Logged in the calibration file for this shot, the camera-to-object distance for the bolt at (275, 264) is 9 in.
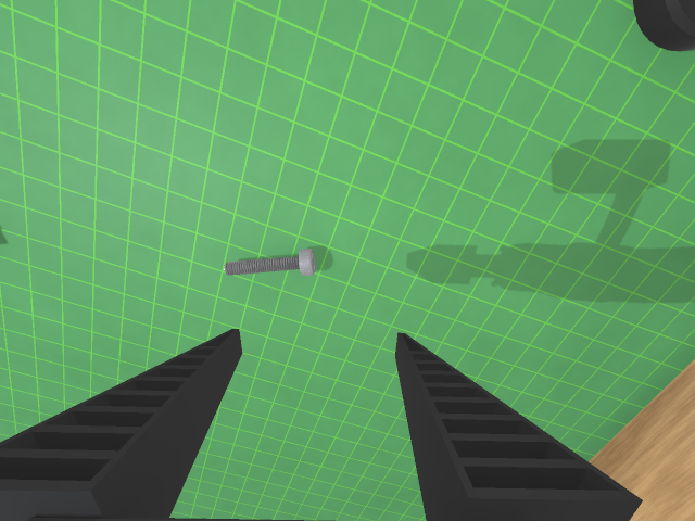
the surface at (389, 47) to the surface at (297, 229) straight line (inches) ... 6
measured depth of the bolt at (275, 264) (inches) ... 9
